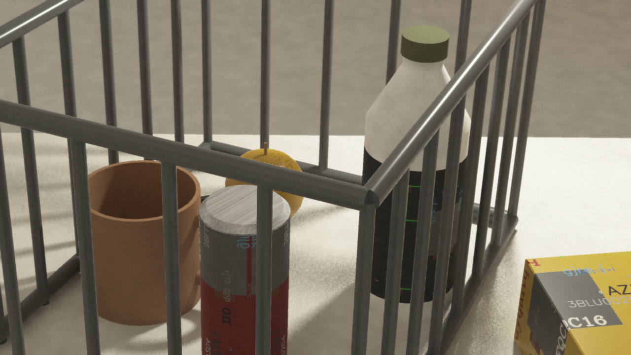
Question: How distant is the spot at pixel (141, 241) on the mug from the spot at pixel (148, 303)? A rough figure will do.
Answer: ~0.05 meters

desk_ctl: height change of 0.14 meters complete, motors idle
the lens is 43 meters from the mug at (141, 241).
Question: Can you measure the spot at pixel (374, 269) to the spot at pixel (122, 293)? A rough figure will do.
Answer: ~0.17 meters

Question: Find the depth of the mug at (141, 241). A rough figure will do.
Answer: 43 meters can't be right. It looks like about 0.77 meters.

